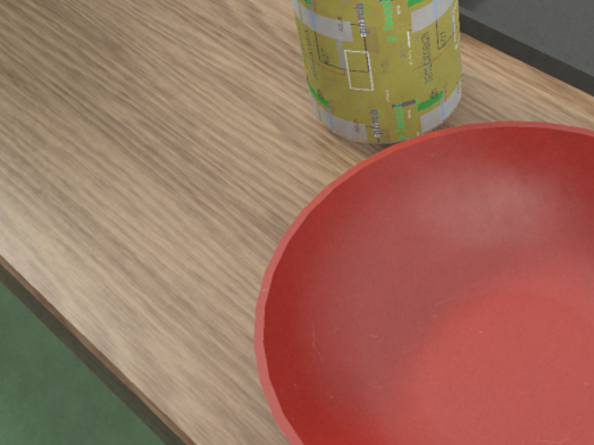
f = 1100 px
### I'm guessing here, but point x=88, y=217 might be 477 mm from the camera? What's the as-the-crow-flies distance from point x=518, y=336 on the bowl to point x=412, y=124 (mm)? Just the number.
107

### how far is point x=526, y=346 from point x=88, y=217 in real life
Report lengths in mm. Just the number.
186

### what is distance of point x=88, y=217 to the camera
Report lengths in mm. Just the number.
454

